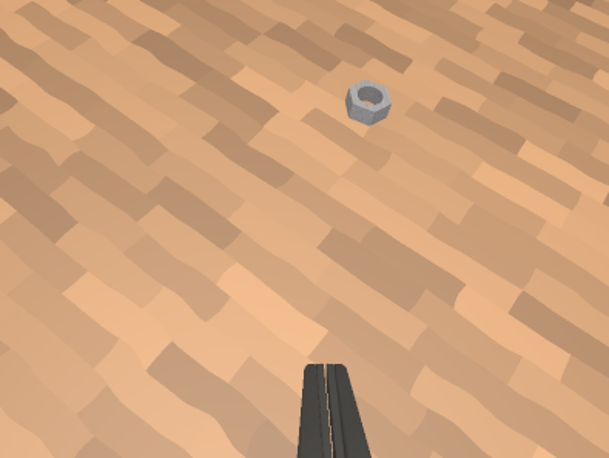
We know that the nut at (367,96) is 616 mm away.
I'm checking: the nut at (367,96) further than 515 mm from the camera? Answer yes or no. Yes
